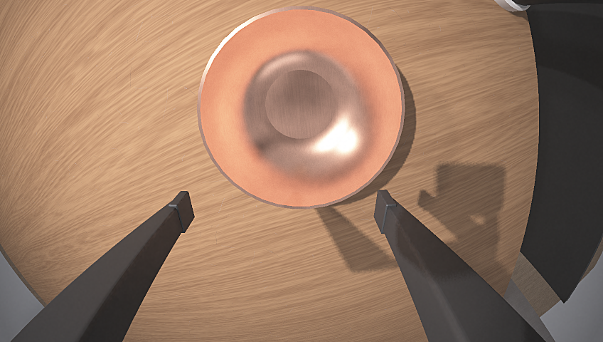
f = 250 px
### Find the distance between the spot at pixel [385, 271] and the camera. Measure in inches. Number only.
13.3

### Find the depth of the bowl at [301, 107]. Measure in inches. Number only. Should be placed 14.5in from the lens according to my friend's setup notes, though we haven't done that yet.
9.2

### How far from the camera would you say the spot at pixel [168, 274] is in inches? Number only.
13.2

